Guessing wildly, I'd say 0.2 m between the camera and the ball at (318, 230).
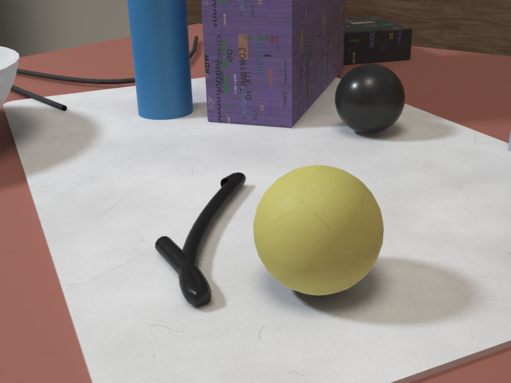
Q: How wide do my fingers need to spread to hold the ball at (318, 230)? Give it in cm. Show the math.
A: Depth ≈ 20.1 cm
Endpoints: (253, 230), (383, 230)
Apparent size = 383 − 253 = 130 px
Focal length ≈ 630 px
Actual size = depth × apparent size ÷ focal length = 20.1 × 130 ÷ 630 = 4.1 cm
